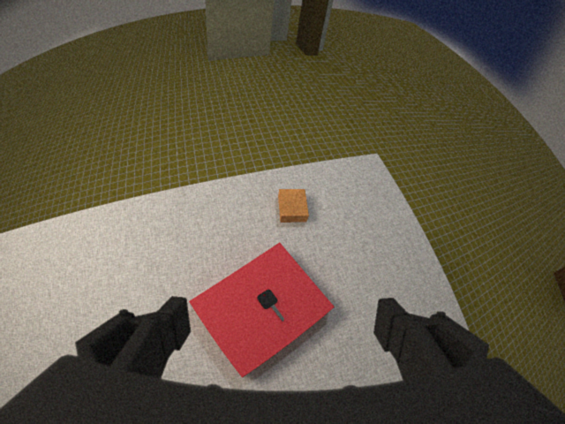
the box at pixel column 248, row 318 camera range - 0.38 m
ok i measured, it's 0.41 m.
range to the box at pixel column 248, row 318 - 0.41 m
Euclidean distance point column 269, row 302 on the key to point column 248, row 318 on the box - 0.04 m
